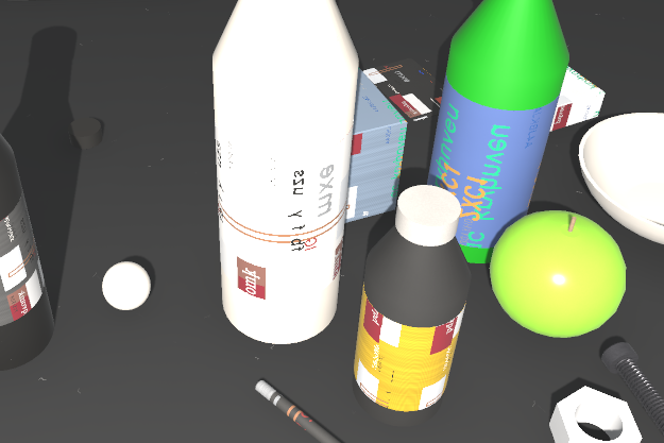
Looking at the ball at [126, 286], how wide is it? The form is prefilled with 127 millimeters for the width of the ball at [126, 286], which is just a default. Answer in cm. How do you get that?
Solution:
Distance ~ 52.4 cm
Opposite edges: (109, 269), (143, 302)
Span in pixels = sqrt((143 - 109)**2 + (302 - 269)**2) = 47 px
Focal length ~ 820 px
True span = distance * span in pixels / focal length = 52.4 * 47 / 820 = 3.0 cm
